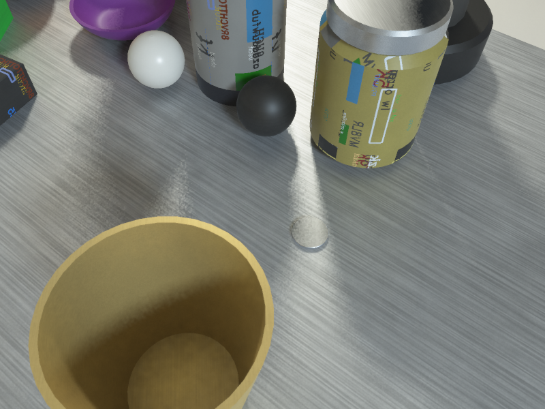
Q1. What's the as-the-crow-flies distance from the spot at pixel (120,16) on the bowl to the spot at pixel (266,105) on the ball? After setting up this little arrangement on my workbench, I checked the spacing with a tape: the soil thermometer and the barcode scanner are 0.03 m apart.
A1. 0.184 m

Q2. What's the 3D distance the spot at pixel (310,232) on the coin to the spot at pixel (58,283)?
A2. 0.153 m

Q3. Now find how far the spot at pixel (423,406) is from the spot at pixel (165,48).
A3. 0.27 m

